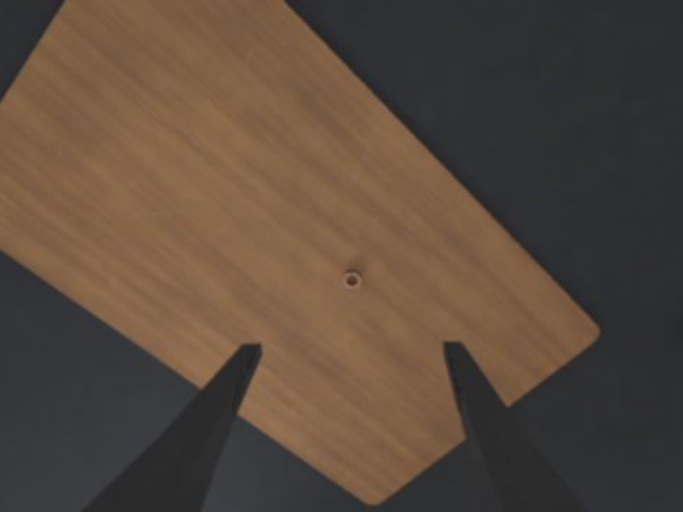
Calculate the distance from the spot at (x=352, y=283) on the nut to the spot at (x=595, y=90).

16.3 centimetres.

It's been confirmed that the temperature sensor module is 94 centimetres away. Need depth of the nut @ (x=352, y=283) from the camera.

25.3 centimetres.

